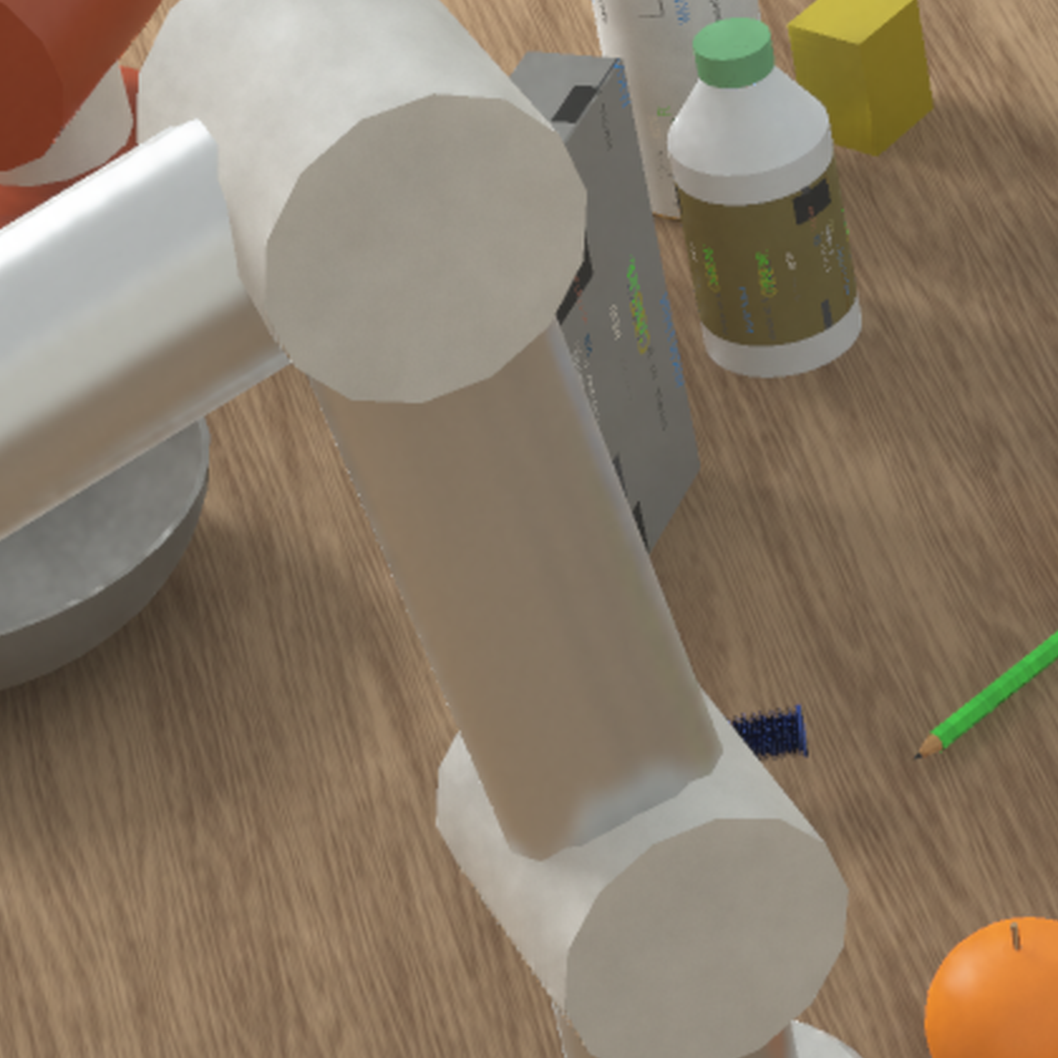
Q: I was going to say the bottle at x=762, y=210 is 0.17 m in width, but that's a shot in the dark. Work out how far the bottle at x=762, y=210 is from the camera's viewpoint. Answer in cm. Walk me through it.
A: Real span ~ 6.1 cm
Edge pixels: (682, 211), (838, 182)
Apparent span = sqrt((838 - 682)**2 + (211 - 182)**2) = 159 px
Focal length ~ 5480 px
Distance from the camera = focal length * real span / apparent span = 5480 * 6.1 / 159 = 210.2 cm
